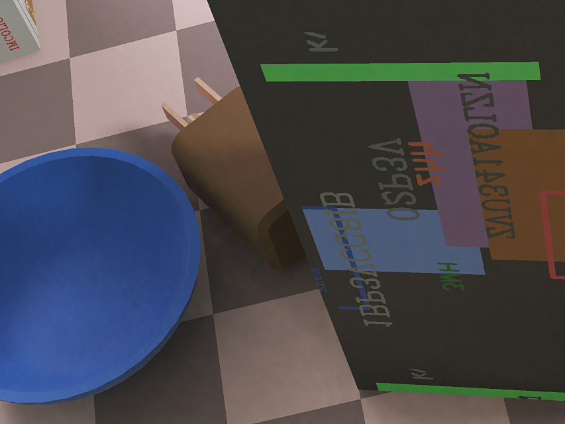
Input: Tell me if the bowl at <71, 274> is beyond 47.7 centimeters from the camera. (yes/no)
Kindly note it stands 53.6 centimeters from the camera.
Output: yes
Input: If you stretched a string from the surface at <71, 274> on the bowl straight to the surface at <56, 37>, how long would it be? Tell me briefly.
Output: It comes to 12.5 centimeters.
